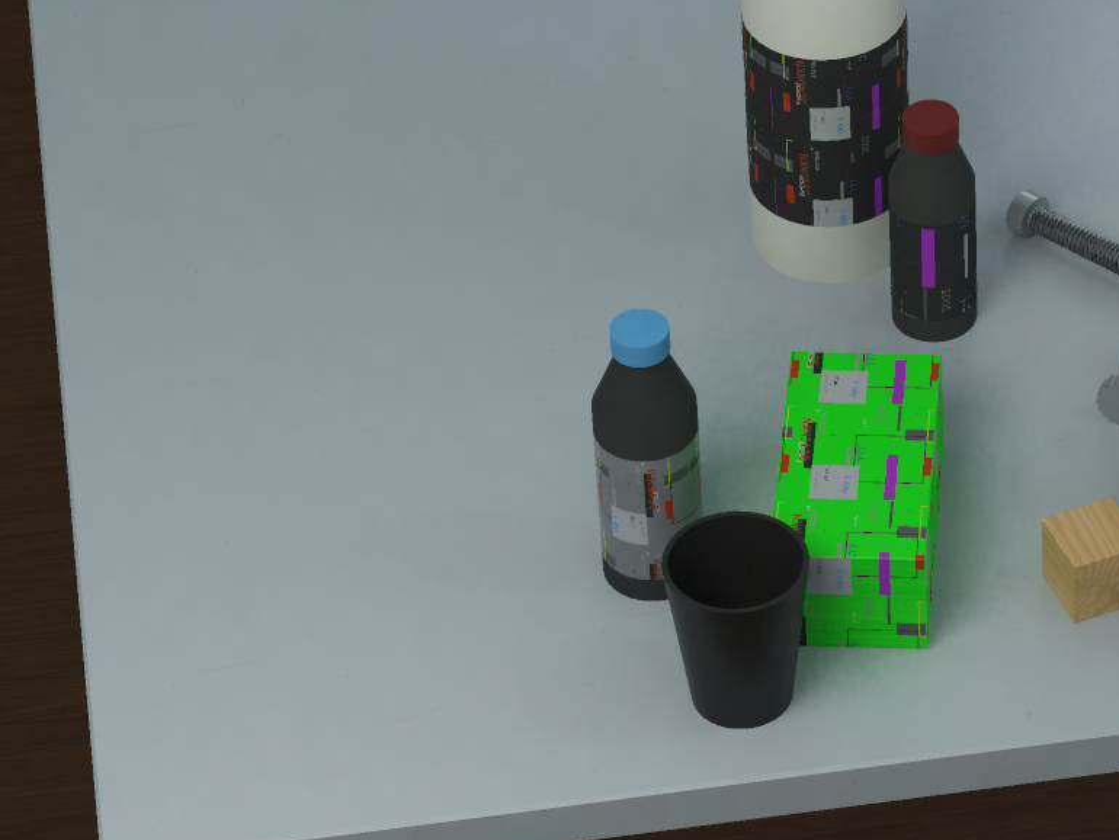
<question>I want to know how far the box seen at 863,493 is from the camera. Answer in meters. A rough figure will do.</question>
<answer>3</answer>
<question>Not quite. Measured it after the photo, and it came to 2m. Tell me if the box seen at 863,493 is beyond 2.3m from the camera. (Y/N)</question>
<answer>N</answer>
